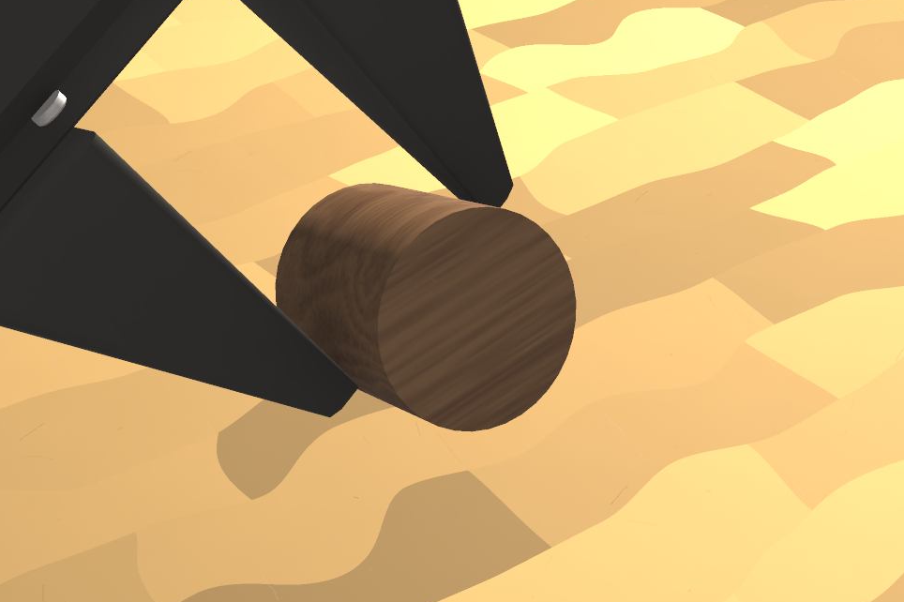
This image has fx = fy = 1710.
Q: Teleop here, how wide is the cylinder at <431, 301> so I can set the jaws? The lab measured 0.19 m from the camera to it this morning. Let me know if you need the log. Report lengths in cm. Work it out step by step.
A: Distance from the camera = 19.0 cm, as given
Edges: (398, 408), (451, 198)
Span in the image = √((451 - 398)² + (408 - 198)²) = 217 px
Real span = distance from the camera · span in the image / focal length = 19.0 · 217 / 1710 = 2.4 cm
